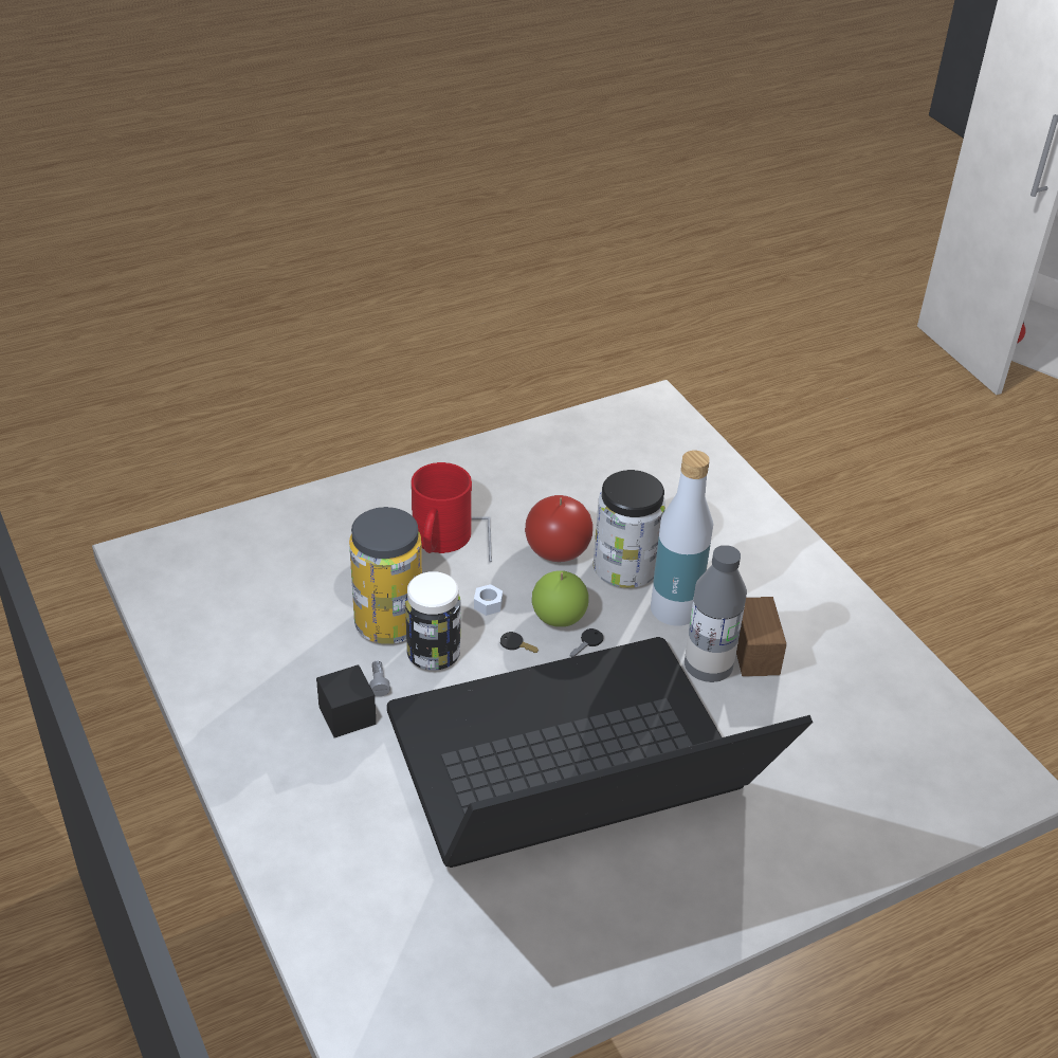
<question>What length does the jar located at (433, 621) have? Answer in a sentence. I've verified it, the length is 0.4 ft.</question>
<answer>You said it's 0.4 ft.</answer>
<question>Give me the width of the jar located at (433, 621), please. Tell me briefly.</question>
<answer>0.2 ft</answer>
